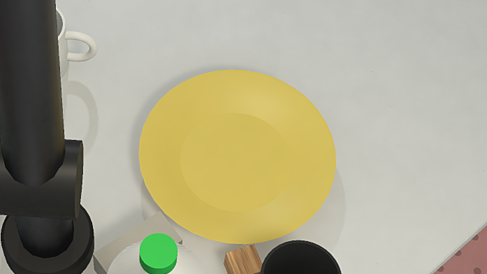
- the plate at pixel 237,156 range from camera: 119.9 cm
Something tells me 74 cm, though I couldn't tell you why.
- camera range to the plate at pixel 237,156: 119.9 cm
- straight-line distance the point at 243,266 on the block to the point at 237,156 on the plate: 14.9 cm
